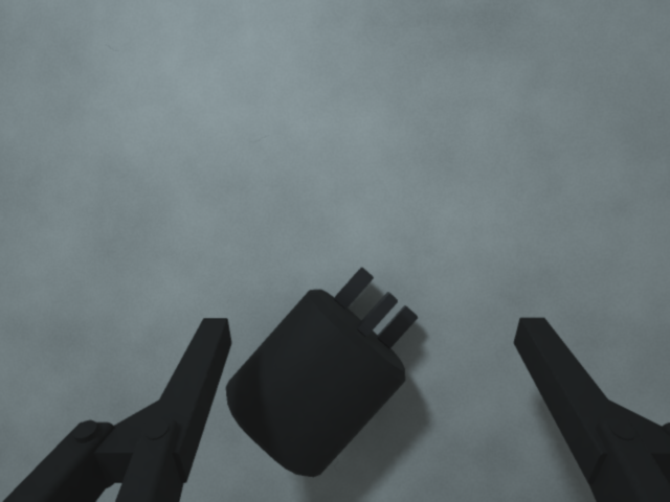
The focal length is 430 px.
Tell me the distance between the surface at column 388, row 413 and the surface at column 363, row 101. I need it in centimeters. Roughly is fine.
~13cm

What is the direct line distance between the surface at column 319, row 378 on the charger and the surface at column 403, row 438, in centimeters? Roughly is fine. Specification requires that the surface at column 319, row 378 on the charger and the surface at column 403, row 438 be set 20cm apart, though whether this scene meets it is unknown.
Roughly 6cm in a straight line.

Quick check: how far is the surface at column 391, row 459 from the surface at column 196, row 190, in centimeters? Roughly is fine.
They're about 14cm apart.

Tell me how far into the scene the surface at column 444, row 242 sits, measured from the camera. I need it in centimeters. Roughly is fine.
I'd estimate 17cm.

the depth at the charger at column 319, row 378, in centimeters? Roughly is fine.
It's roughly 13cm from the lens.

